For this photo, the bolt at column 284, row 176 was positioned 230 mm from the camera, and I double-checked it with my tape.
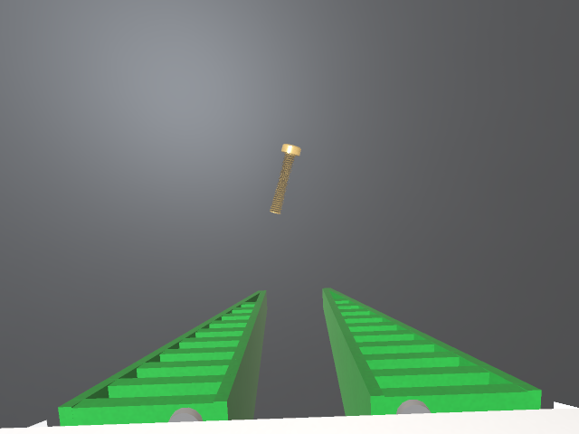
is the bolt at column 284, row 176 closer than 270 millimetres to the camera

yep

